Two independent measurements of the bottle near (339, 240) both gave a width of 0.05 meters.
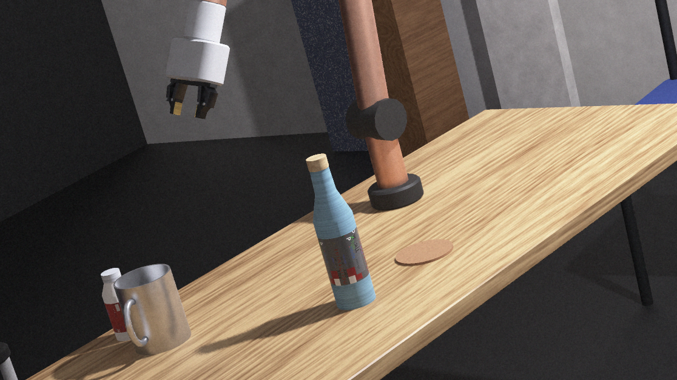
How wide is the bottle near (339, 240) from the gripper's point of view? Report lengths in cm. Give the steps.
Real span = 5.0 cm (your figure)
No estimate is needed, so the answer is 5.0 cm.
